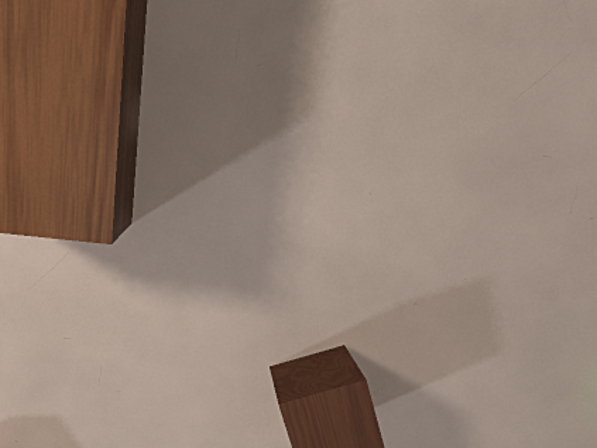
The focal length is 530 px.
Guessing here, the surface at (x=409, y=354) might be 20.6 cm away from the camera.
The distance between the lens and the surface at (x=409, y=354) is 24.9 cm.
